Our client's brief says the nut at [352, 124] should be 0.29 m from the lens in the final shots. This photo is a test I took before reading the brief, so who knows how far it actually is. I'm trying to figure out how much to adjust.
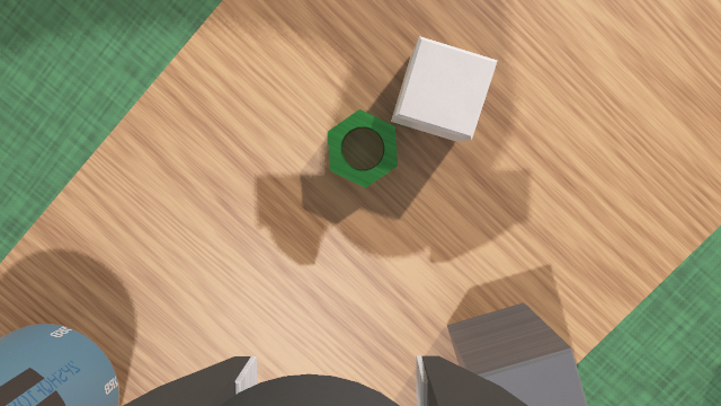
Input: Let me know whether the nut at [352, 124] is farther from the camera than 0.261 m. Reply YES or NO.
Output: NO.
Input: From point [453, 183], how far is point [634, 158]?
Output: approx 0.092 m
